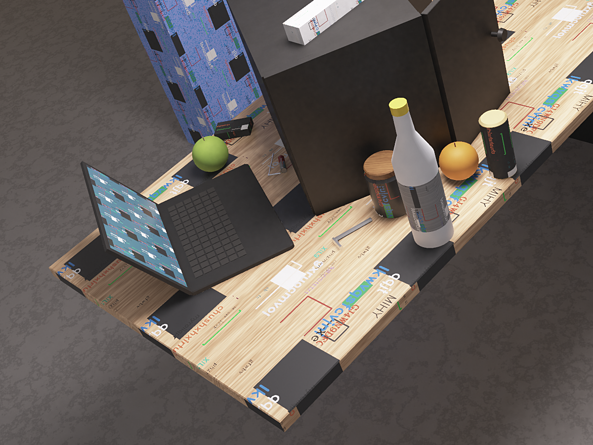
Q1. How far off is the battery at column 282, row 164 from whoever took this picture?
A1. 2 m.

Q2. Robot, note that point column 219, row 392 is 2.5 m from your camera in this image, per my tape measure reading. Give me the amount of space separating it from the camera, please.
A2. 2.5 m.

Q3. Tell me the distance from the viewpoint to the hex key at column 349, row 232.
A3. 1.8 m.

